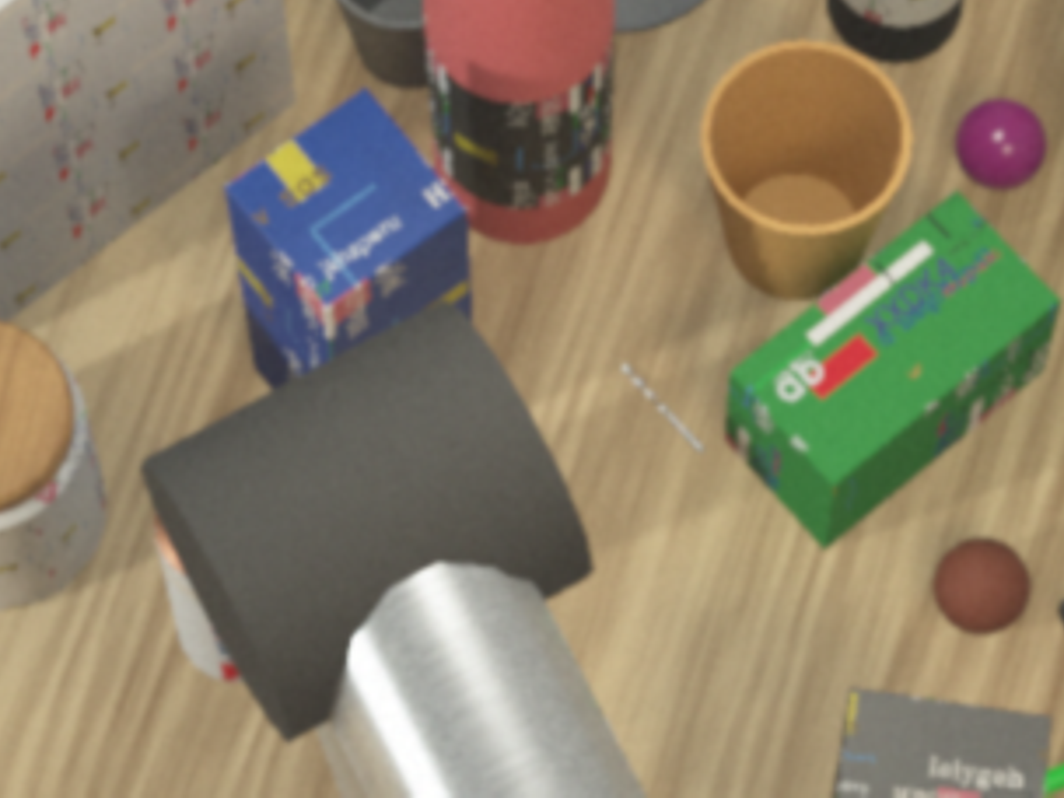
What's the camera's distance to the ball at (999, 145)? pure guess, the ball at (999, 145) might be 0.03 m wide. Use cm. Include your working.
Actual span ≈ 3.8 cm
Edge pixels: (953, 145), (1044, 145)
Span in pixels = 1044 - 953 = 91 px
Focal length ≈ 5020 px
Distance = focal length * actual span / span in pixels = 5020 * 3.8 / 91 = 209.6 cm
